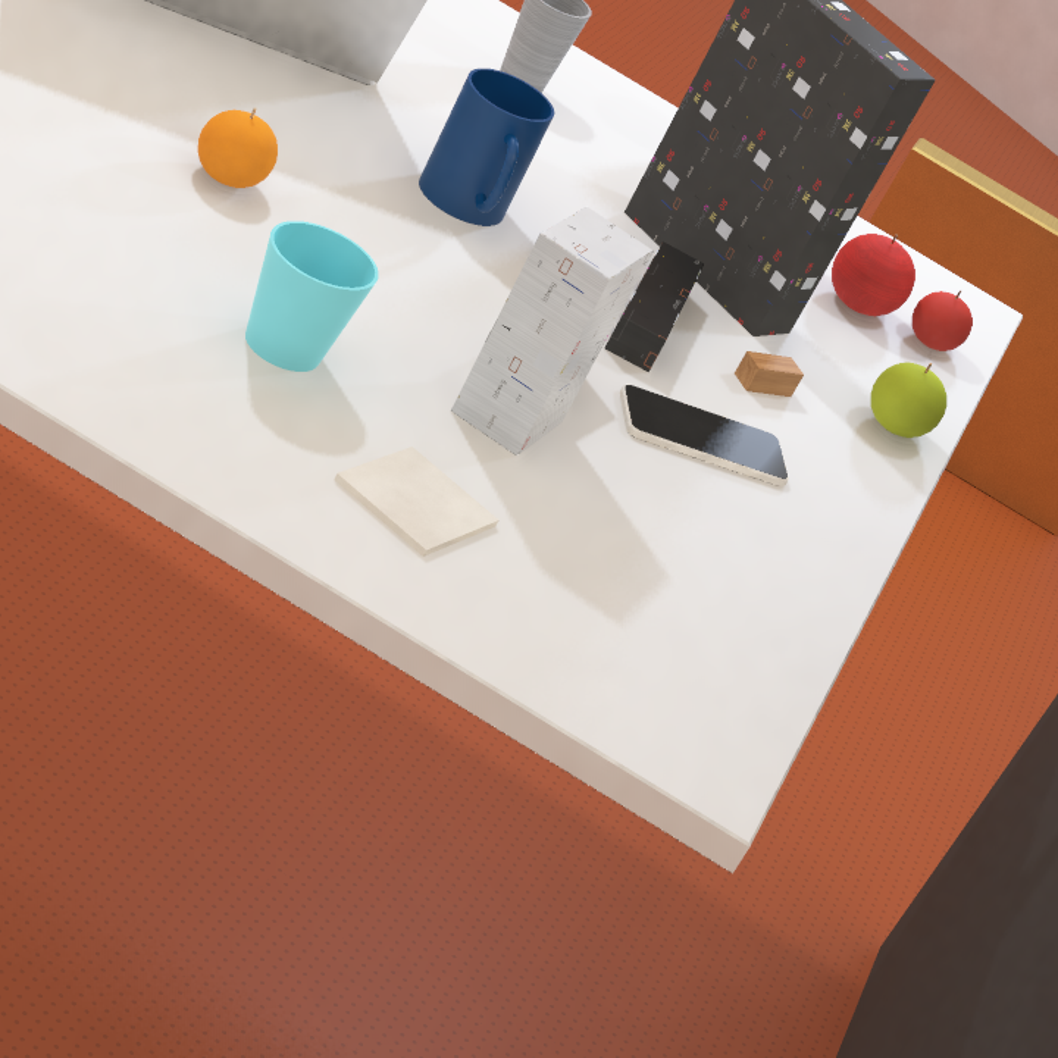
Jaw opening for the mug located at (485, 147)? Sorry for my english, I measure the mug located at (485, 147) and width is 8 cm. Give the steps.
True span = 8.0 cm (your figure)
Answer: 8.0 cm
